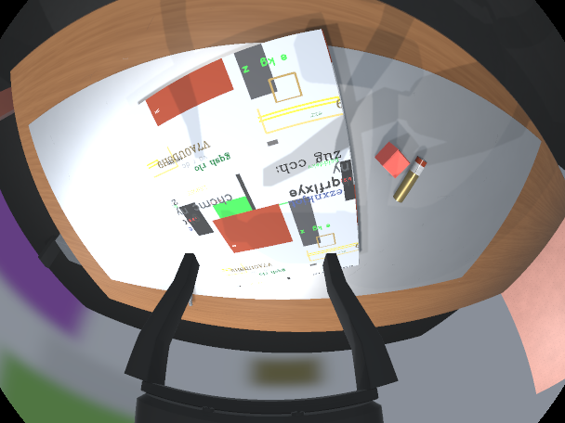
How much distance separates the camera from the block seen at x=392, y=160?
131 mm
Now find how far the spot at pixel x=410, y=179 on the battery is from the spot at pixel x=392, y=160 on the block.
36 mm
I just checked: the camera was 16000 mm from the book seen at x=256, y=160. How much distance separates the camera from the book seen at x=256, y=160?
Roughly 137 mm. The 16000 mm figure must have the wrong number or unit.
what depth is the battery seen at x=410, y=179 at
150 mm
